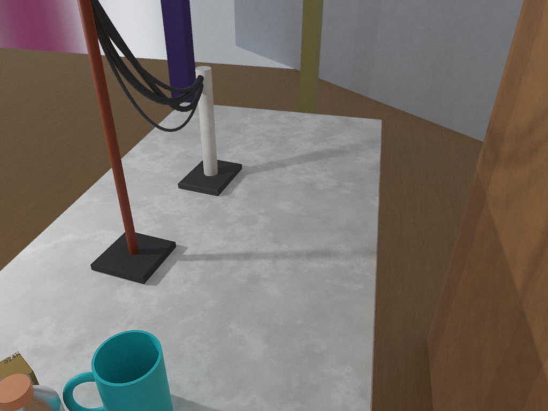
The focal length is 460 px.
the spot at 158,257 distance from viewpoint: 0.748 m.
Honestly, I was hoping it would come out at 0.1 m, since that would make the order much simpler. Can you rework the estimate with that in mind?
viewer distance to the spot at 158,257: 0.748 m.
